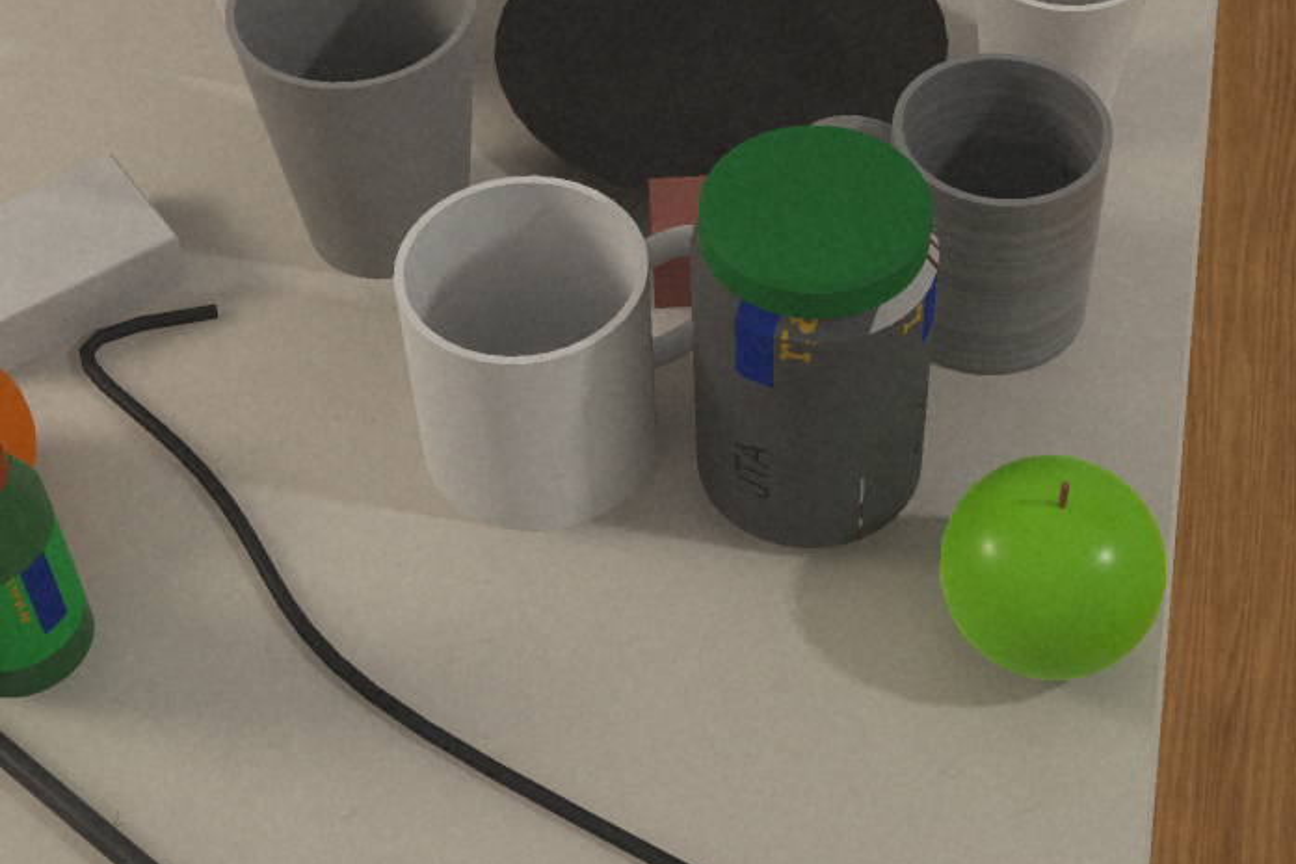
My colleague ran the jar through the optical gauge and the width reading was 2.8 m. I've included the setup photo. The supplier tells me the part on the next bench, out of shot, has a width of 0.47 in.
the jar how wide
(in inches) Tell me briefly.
About 2.8 in, going by the photo. Is 2.8 m a typo?

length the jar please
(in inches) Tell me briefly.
Roughly 5.5 in at its longest.

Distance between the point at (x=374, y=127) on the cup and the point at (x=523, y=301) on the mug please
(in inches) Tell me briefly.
3.1 in or so.

